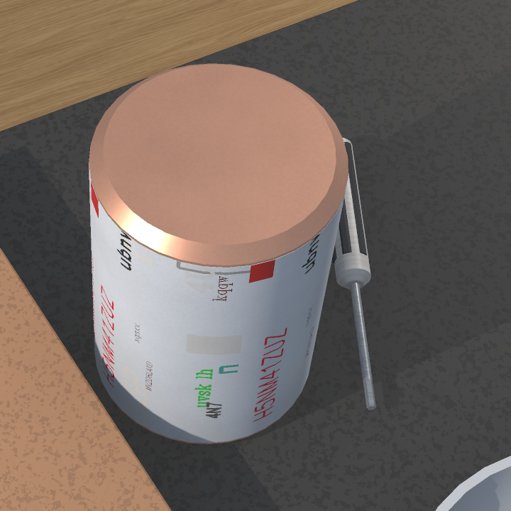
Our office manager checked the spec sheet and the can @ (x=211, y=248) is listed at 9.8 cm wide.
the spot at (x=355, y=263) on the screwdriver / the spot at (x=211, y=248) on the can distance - 17.5 cm
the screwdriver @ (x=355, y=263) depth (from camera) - 69.4 cm
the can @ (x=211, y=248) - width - 9.8 cm
